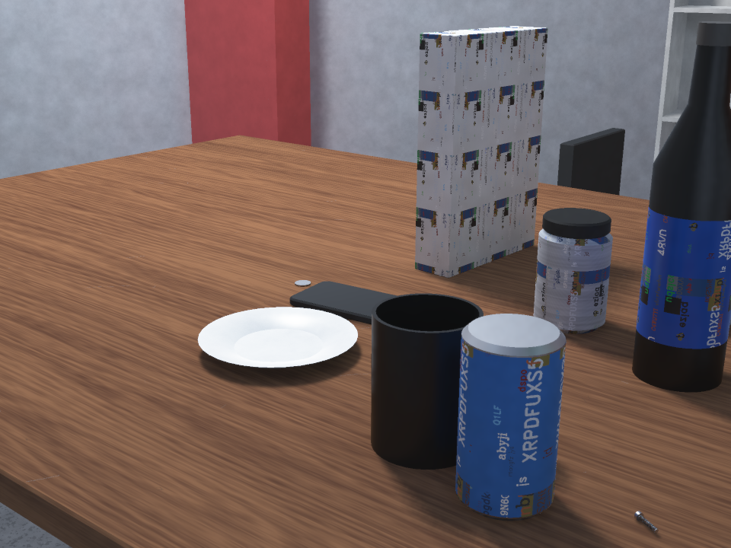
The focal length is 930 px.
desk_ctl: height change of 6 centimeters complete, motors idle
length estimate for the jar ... 12 centimeters
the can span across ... 6 centimeters
